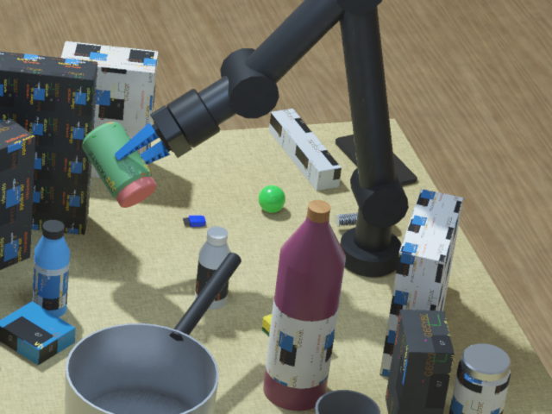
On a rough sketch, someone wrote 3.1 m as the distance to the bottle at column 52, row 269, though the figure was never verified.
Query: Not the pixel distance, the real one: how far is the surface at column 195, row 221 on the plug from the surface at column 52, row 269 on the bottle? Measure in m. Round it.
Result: Roughly 0.3 m
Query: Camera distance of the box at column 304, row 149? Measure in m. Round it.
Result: Roughly 3.4 m
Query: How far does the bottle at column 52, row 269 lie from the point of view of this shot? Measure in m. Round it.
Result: Roughly 3 m
